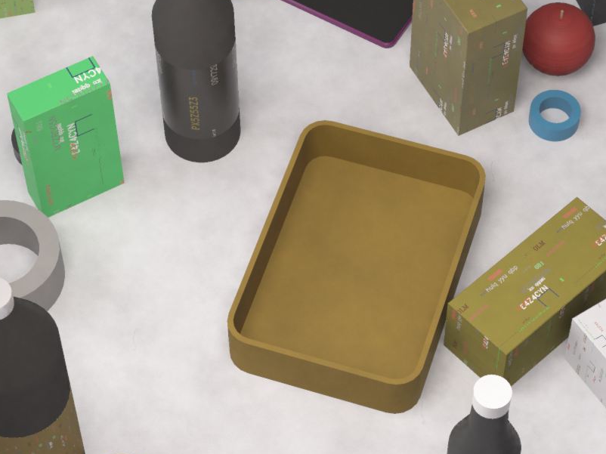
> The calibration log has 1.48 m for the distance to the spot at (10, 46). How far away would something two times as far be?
2.96 m.
